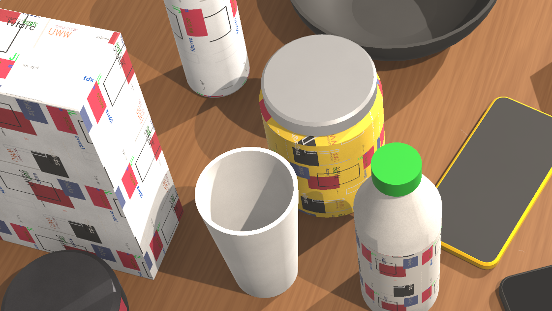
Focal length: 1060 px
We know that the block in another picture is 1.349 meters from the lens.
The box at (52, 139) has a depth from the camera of 0.648 meters.
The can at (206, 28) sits 0.793 meters from the camera.
